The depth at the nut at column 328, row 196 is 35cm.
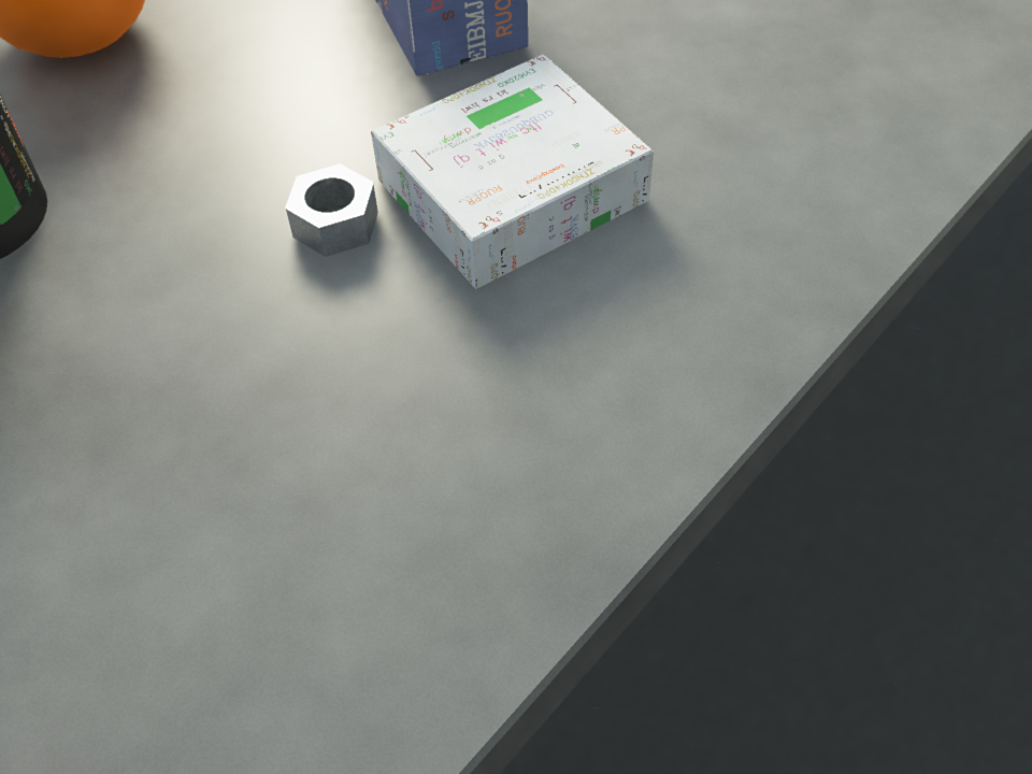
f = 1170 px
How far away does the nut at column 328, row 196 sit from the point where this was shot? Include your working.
Depth ≈ 35.0 cm (given)
So the depth is 35.0 cm.
